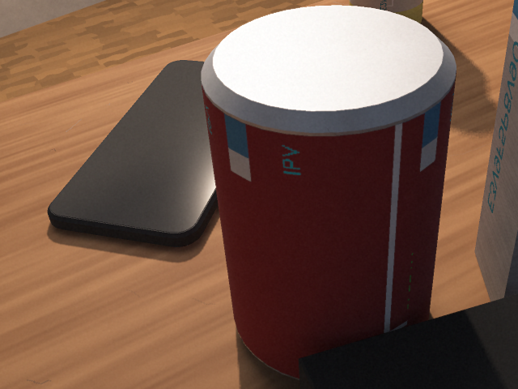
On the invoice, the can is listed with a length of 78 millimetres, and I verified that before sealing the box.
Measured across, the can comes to 50 millimetres.
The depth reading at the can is 132 millimetres.
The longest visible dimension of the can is 78 millimetres.
